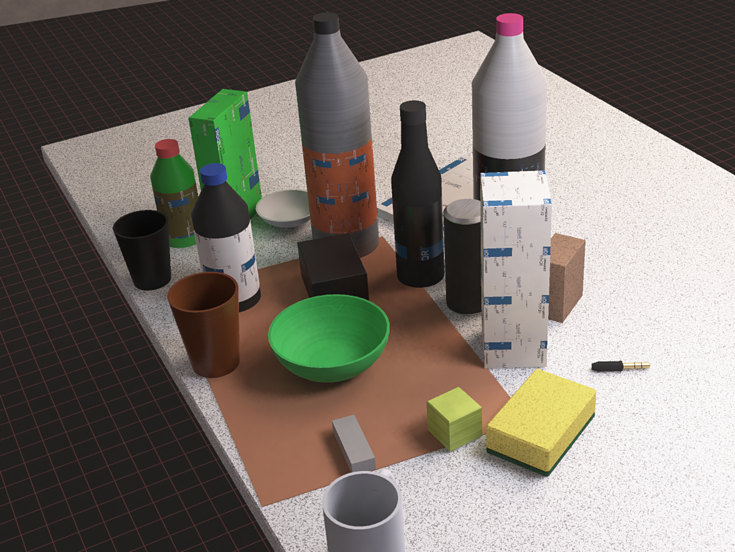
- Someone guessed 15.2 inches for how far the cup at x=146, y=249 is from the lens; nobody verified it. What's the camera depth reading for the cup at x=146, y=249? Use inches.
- 52.7 inches.
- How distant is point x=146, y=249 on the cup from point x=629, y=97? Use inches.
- 90.2 inches.
